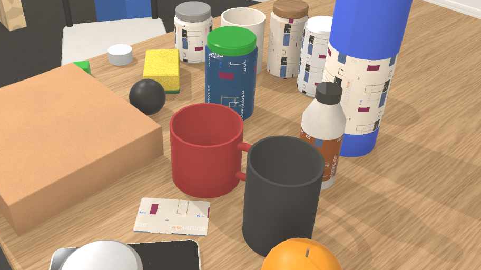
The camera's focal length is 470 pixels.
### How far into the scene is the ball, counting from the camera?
around 69.9 centimetres

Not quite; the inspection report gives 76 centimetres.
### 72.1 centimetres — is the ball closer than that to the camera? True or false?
false

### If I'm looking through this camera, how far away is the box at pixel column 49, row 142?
around 65 centimetres

